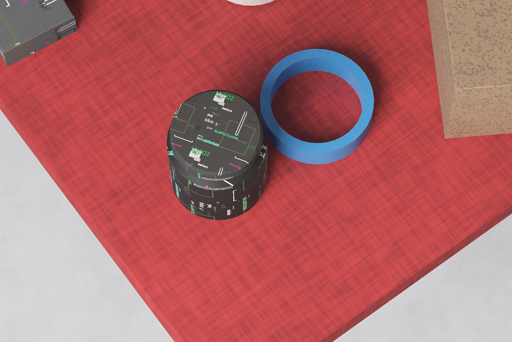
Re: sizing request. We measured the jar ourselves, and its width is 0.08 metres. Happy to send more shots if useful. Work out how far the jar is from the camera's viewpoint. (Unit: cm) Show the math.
True span = 8.0 cm (as stated)
Opposite edges: (168, 154), (267, 154)
Span in pixels = 267 - 168 = 99 px
Focal length ≈ 1900 px
Distance from the camera = focal length · true span / span in pixels = 1900 · 8.0 / 99 = 153.5 cm
